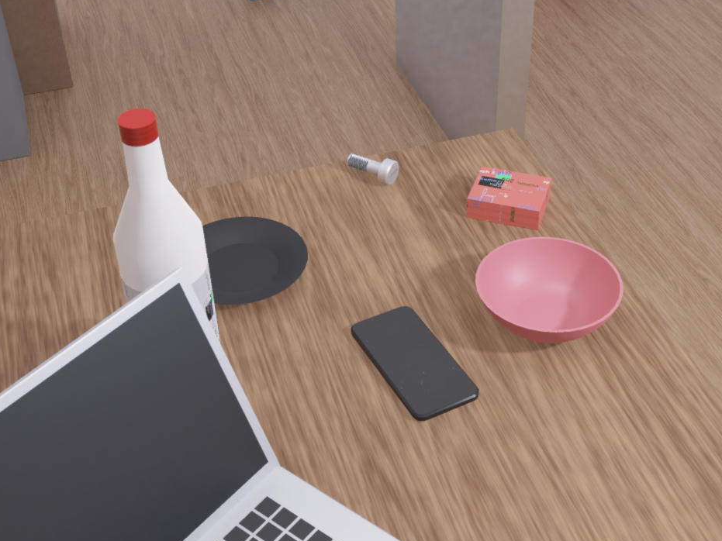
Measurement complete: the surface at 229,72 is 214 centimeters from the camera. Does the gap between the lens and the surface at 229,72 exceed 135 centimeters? yes
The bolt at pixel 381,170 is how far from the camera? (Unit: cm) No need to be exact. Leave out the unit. 92
